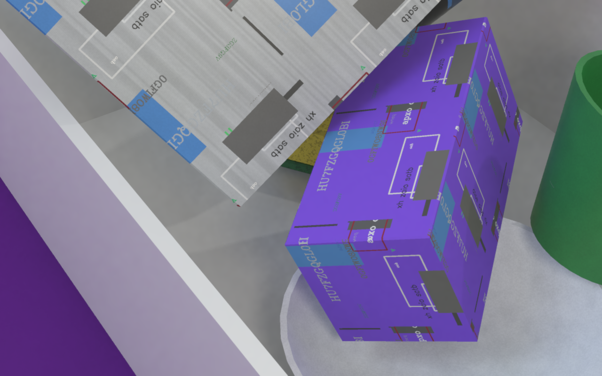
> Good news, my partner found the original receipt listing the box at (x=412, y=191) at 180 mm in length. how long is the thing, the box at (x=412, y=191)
180 mm
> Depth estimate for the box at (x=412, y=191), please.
503 mm
